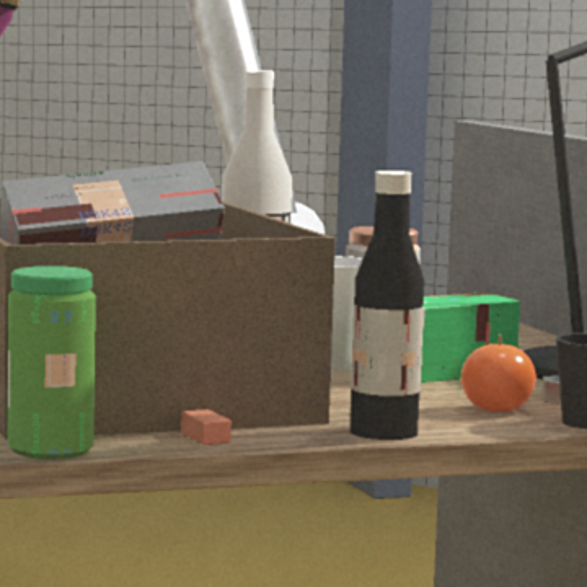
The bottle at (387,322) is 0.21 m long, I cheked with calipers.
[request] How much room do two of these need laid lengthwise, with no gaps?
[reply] 0.42 m
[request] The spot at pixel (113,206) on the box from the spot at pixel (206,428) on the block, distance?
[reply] 0.23 m
